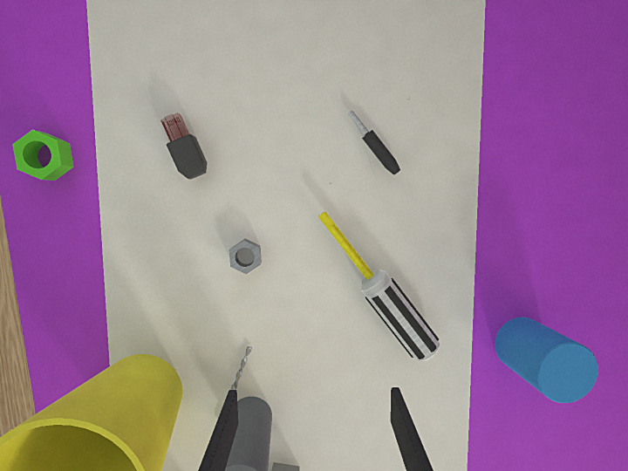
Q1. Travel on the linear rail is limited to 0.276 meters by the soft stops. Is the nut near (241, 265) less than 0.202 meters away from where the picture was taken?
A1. nope

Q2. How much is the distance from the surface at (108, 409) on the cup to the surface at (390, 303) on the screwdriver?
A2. 0.163 meters

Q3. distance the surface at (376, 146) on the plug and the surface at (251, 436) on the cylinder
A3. 0.192 meters

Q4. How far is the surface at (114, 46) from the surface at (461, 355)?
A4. 0.308 meters

